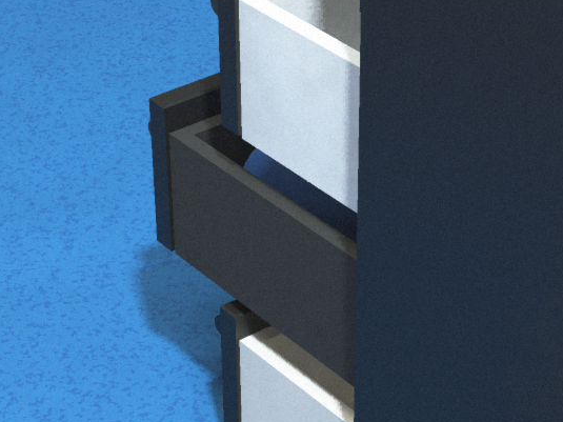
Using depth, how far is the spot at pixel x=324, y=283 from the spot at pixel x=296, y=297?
0.026 metres
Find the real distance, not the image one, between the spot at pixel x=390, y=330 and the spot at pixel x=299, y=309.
0.081 metres
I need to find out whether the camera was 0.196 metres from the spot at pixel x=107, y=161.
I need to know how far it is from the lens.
1.108 metres
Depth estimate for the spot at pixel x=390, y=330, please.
0.705 metres
